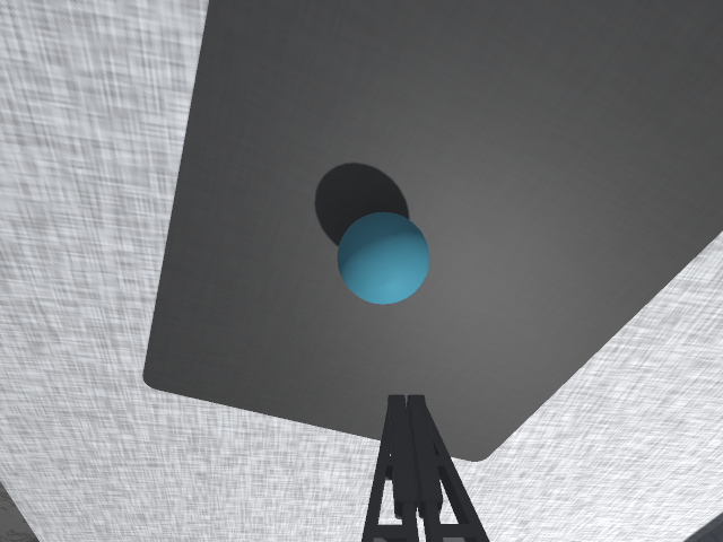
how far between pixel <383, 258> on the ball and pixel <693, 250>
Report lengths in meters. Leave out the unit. 0.28
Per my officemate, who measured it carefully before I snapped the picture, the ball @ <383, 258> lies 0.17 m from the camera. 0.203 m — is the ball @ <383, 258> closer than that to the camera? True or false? true
